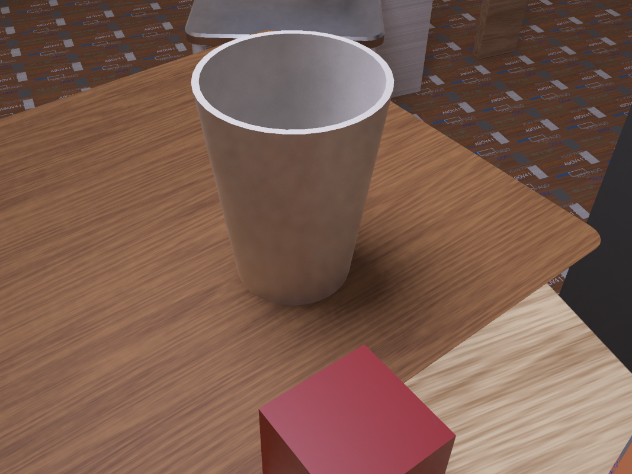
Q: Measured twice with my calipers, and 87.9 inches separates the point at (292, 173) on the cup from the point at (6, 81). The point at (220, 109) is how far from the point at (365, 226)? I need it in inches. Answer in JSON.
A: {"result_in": 4.3}
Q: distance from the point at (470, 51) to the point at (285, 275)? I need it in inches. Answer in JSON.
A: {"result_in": 89.3}
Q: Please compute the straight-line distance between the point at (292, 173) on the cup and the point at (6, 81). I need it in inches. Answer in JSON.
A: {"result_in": 87.9}
